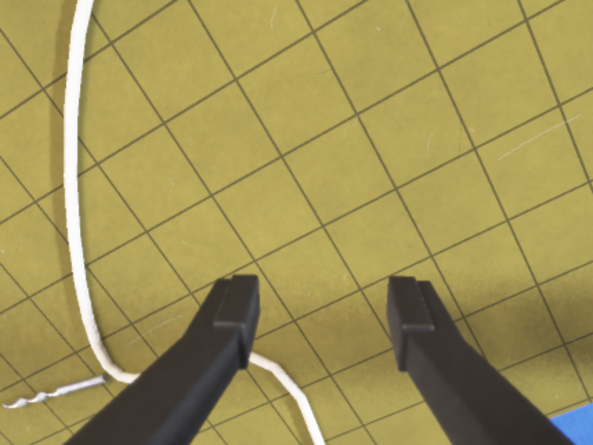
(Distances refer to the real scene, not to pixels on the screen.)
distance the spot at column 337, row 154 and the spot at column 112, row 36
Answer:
11.9 cm
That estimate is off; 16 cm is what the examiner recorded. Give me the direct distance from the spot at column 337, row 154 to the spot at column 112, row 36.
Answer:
16 cm
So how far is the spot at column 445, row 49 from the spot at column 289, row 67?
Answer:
9.7 cm
